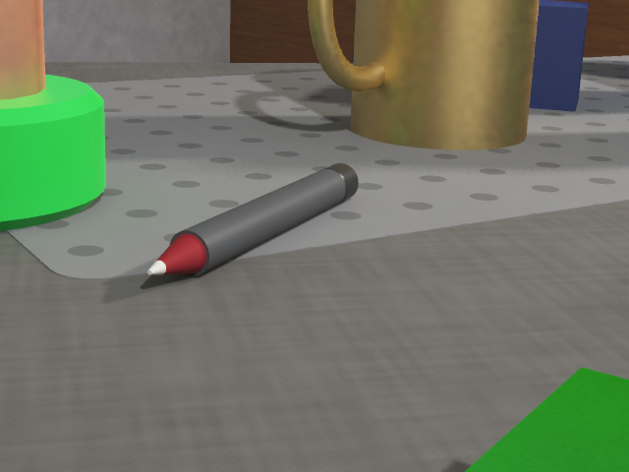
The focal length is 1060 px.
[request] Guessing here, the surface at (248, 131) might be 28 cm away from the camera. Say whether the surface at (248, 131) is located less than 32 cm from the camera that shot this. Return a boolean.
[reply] False
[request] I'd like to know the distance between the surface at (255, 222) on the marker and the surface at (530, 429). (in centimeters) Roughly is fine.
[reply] Around 17 cm.
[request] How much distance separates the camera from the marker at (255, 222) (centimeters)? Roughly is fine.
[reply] Around 29 cm.
